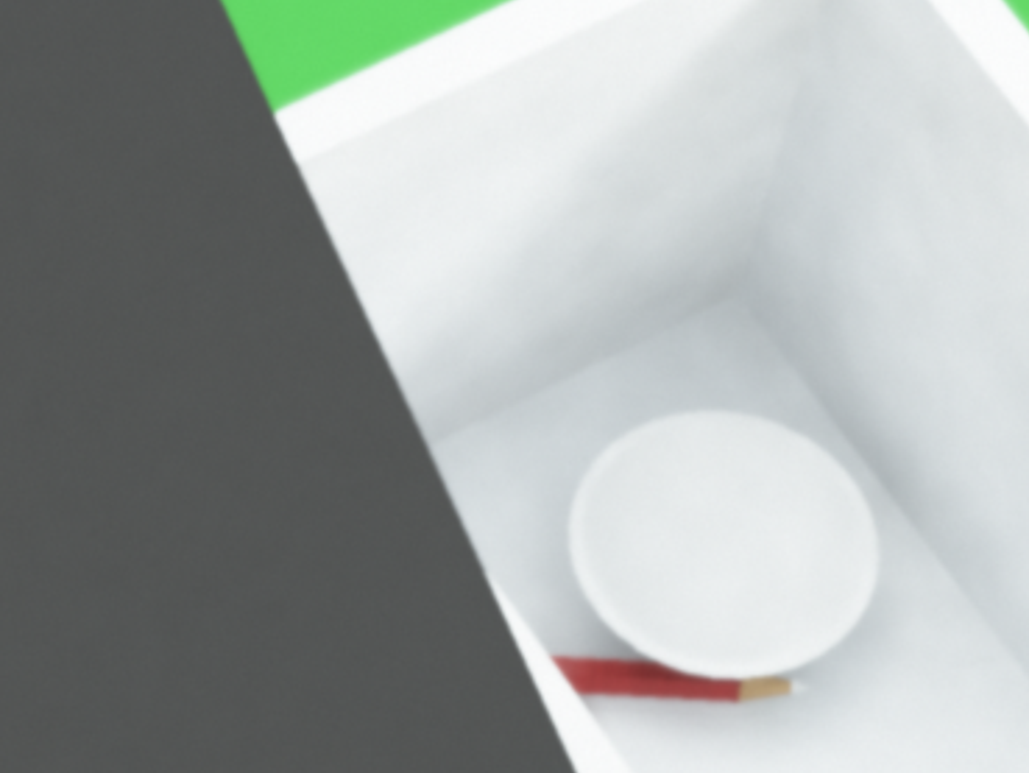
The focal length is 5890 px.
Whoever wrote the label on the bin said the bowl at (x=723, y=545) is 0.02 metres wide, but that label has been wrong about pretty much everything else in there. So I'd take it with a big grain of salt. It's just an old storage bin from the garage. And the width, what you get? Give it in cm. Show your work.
Distance from the camera: about 145.5 cm
Endpoints: (585, 475), (859, 613)
Apparent span = sqrt((859 - 585)^2 + (613 - 475)^2) = 307 px
Real span = distance from the camera * apparent span / focal length = 145.5 * 307 / 5890 = 7.6 cm
